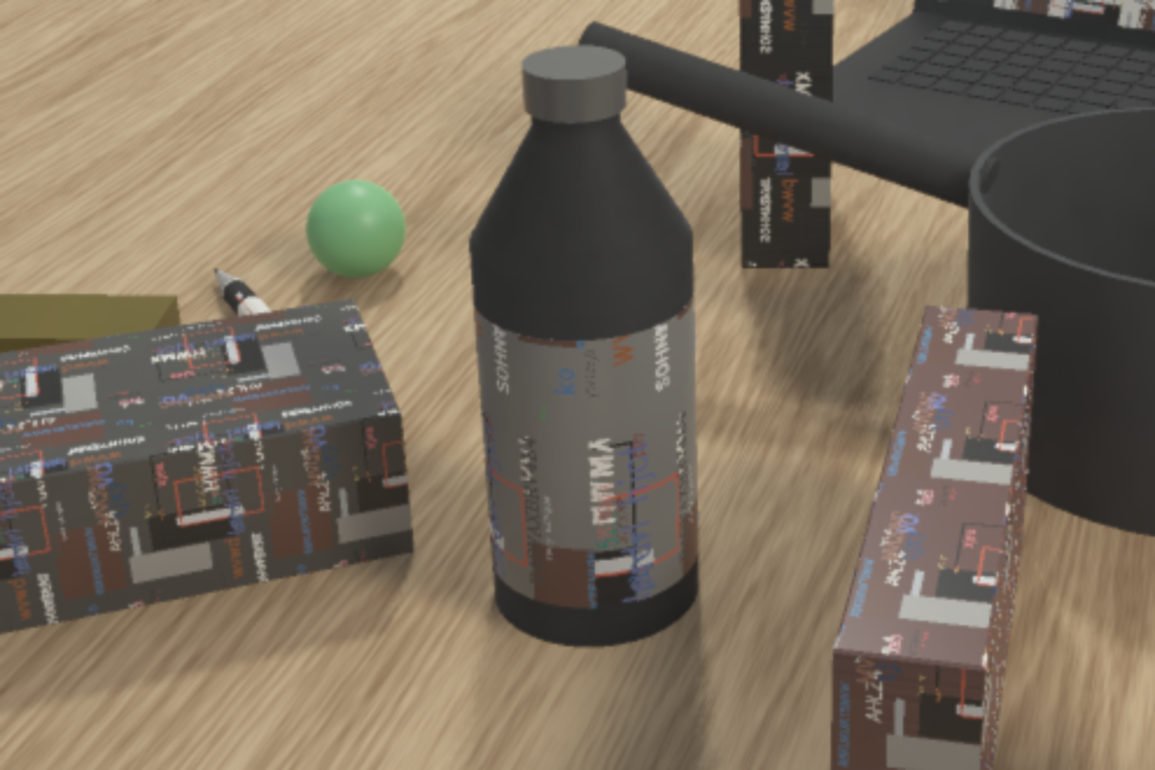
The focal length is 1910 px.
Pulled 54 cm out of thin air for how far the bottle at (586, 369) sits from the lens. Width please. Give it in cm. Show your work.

Distance from the camera ~ 57.1 cm
Edges: (476, 350), (693, 341)
Size in the image = sqrt((693 - 476)**2 + (350 - 341)**2) = 217 px
Physical size = distance from the camera * size in the image / focal length = 57.1 * 217 / 1910 = 6.5 cm
